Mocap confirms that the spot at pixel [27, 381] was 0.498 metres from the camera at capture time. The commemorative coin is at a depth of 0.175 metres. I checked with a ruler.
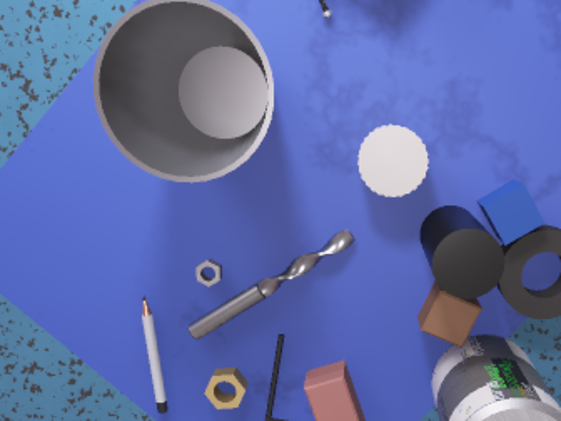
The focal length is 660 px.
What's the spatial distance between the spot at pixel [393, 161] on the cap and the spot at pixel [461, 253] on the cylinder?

0.082 metres

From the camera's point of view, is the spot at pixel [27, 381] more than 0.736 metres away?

no

